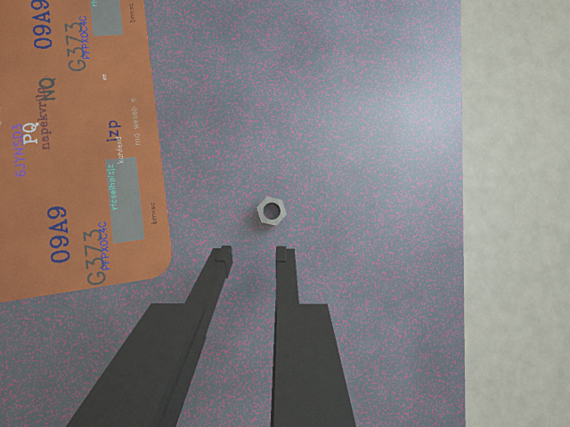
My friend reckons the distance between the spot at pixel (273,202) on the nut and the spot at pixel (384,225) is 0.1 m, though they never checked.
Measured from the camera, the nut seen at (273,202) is 0.19 m away.
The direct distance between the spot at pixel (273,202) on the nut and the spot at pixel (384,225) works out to 0.09 m.
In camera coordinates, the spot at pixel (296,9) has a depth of 0.21 m.
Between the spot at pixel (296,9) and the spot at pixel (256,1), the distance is 0.03 m.
